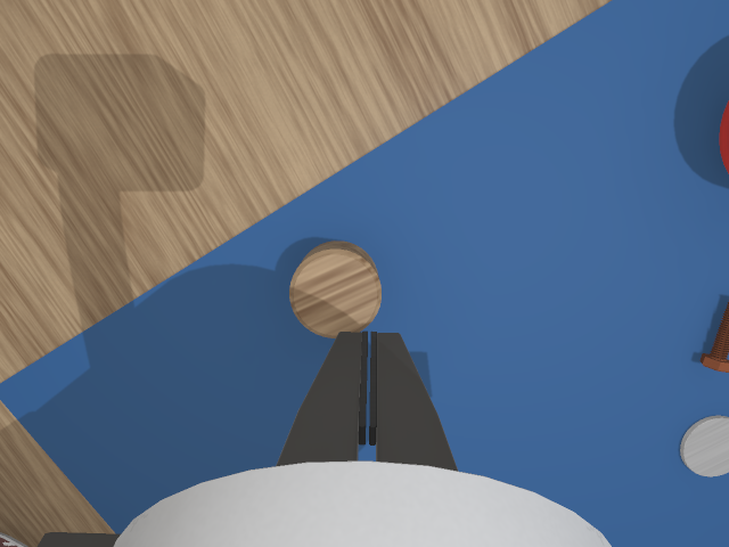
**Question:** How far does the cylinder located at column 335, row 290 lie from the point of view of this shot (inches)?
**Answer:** 4.9

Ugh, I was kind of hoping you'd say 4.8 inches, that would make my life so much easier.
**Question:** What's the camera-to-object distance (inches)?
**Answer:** 4.9

